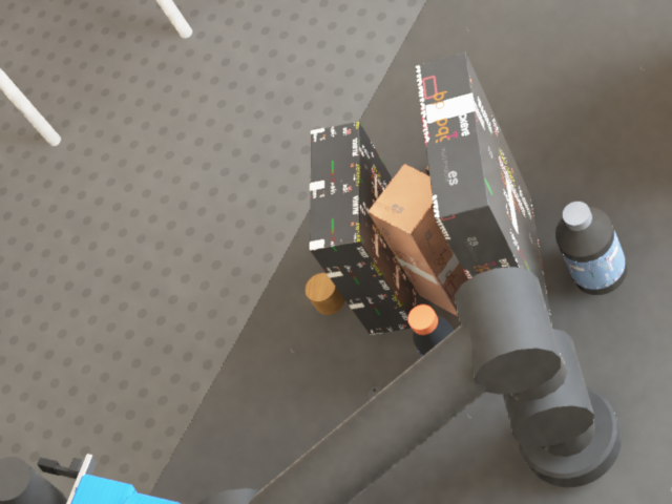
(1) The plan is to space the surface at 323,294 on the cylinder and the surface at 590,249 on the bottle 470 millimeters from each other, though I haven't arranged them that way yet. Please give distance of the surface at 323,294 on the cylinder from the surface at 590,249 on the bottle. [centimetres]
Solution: 34
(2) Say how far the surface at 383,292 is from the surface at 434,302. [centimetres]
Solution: 10
